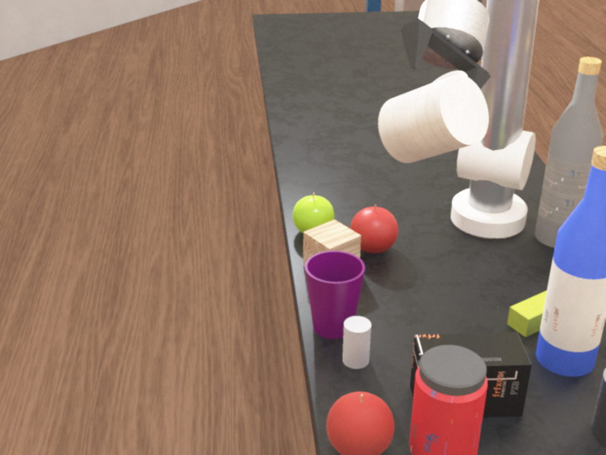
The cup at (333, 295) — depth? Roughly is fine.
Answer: Looks like 111 cm.
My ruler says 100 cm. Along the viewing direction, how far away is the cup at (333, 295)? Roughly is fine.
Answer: The depth is 100 cm.
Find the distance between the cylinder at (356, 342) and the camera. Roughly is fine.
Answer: 97 cm from the camera.
